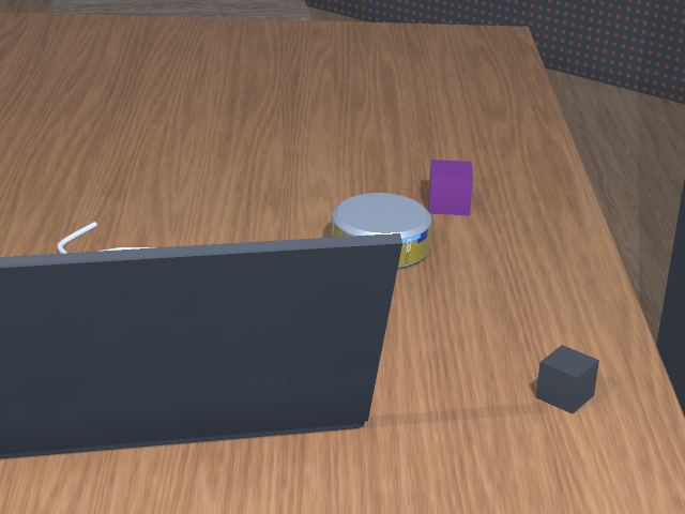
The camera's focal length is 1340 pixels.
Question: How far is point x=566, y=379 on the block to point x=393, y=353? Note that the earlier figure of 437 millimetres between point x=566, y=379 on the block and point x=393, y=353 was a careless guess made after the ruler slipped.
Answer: ~139 millimetres

